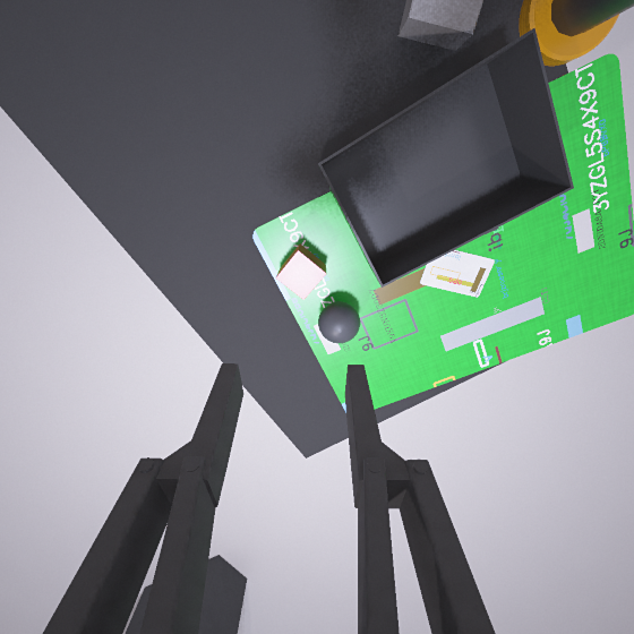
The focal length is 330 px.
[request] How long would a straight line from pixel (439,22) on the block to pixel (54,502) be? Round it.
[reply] 93 inches
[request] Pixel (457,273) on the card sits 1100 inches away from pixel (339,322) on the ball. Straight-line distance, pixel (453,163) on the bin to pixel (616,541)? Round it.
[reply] 97 inches
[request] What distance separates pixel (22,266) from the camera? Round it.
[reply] 47 inches
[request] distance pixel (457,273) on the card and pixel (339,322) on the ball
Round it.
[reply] Roughly 7 inches. The 1100 inches figure must have the wrong number or unit.
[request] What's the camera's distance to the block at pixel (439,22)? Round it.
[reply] 12 inches
